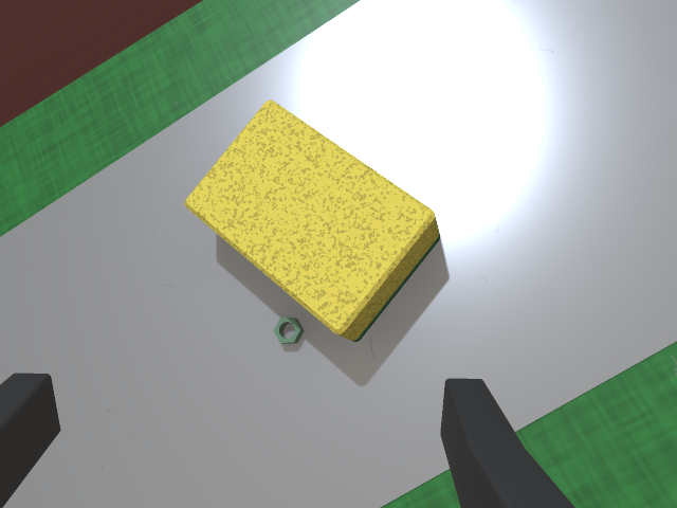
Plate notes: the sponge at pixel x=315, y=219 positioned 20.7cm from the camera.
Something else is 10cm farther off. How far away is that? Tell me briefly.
Going by the figure you gave, it's 30.7cm.
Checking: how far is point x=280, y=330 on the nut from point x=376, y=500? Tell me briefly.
Straight line: 7.5cm.
